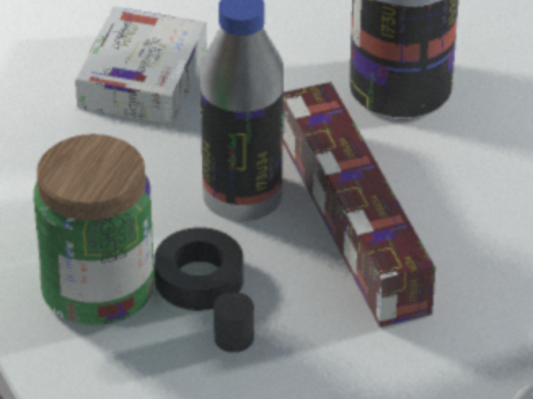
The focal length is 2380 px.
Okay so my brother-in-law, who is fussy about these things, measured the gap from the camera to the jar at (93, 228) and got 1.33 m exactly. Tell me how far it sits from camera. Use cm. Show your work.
Depth: about 133.0 cm, as given
There's nothing to calculate: the depth is 133.0 cm.
